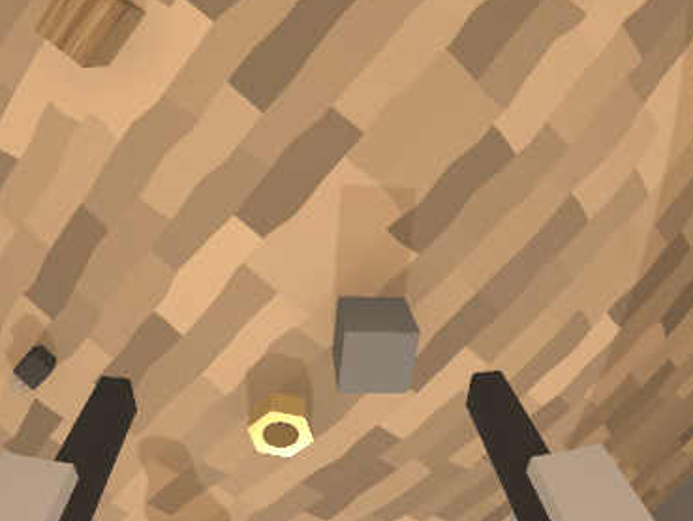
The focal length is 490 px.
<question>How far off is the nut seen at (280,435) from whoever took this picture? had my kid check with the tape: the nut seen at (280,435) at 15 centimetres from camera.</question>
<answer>15 centimetres</answer>
